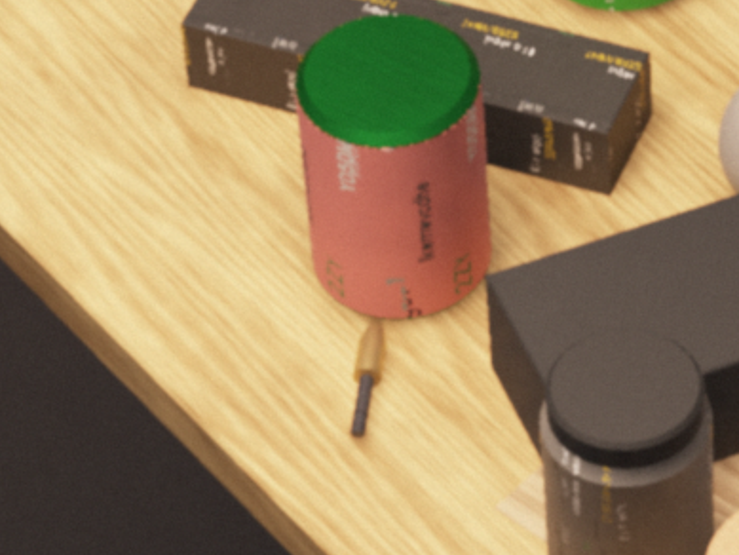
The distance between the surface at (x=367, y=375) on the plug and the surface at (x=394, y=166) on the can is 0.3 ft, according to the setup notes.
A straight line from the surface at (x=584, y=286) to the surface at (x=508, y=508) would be 0.3 ft long.
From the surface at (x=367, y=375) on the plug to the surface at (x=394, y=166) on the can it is 0.3 ft.
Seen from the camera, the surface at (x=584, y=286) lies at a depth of 6.4 ft.
